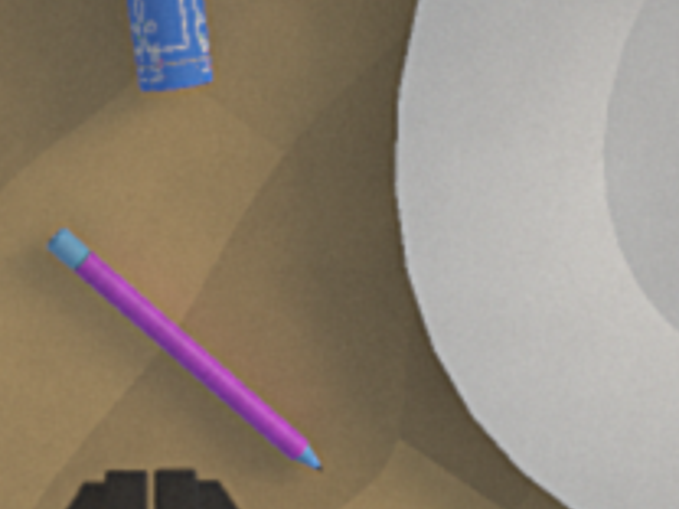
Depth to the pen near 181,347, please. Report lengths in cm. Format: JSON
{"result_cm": 25.6}

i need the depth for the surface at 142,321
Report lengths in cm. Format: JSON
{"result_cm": 25.3}

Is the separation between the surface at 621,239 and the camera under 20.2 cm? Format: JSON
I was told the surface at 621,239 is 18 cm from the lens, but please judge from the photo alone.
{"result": false}

